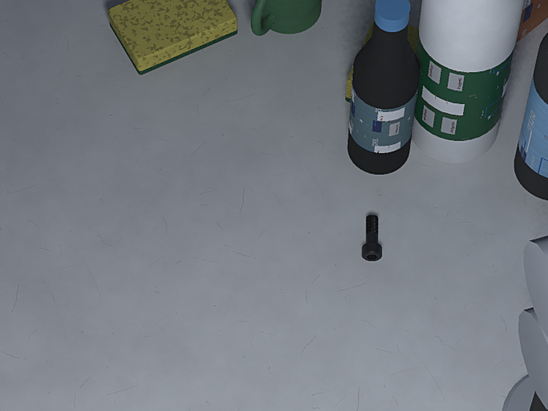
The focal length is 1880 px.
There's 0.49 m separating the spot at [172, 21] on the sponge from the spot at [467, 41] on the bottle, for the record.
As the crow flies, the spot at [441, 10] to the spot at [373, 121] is 0.21 m.
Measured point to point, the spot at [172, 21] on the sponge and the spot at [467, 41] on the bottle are 0.49 m apart.
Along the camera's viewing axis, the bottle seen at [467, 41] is 2.27 m out.
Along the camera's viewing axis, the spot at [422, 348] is 2.37 m out.
